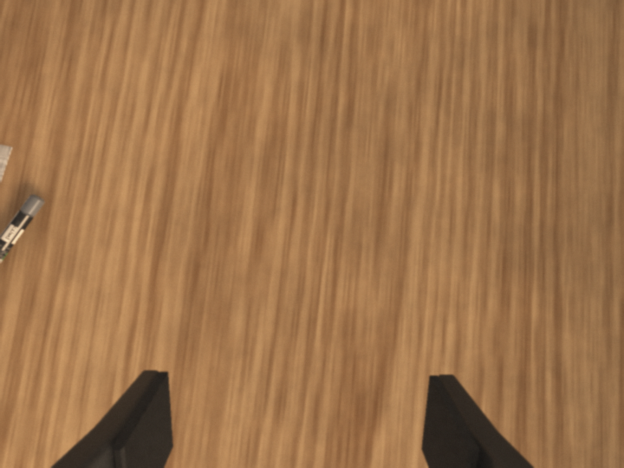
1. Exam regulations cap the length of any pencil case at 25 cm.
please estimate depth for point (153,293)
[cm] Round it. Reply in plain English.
Approximately 21 cm.
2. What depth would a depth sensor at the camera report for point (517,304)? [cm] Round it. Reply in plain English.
The depth is 23 cm.
